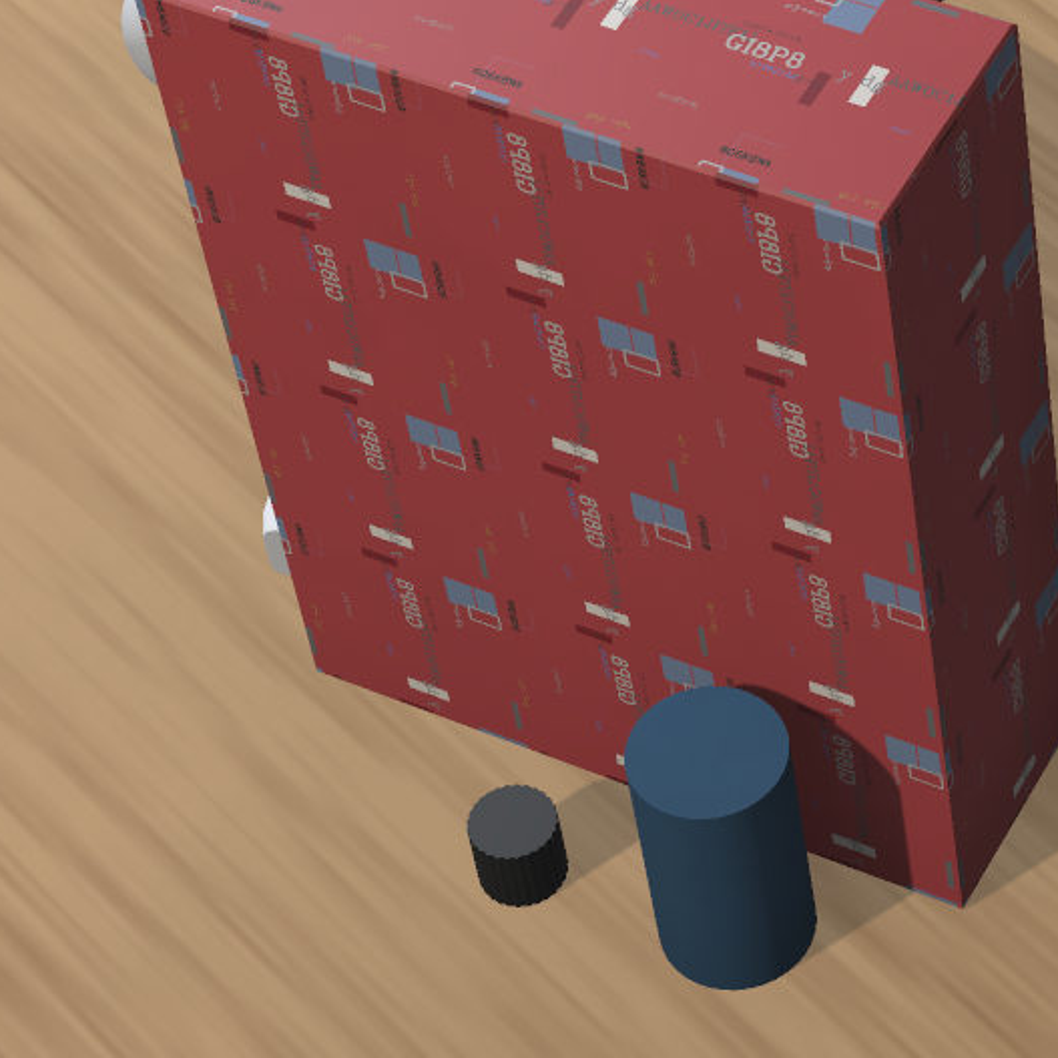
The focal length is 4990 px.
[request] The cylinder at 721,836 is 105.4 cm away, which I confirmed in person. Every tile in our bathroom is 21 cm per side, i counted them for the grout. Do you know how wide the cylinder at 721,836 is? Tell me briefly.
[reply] 3.4 cm
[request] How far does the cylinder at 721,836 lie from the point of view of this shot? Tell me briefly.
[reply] The camera is 105.4 cm from the cylinder at 721,836.
